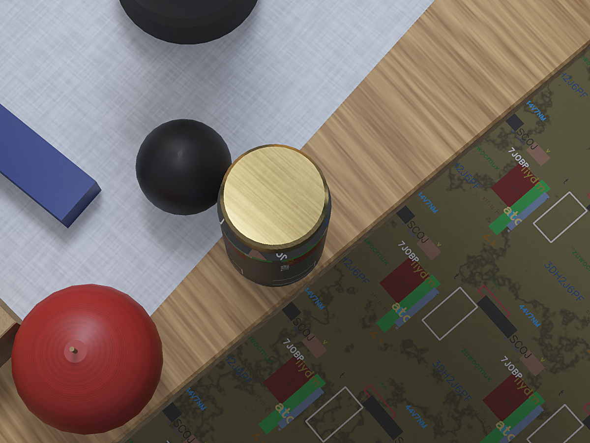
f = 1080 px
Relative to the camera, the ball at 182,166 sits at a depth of 60.8 cm.
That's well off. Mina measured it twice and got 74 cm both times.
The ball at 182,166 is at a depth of 74 cm.
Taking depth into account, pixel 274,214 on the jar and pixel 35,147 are 21.8 cm apart.
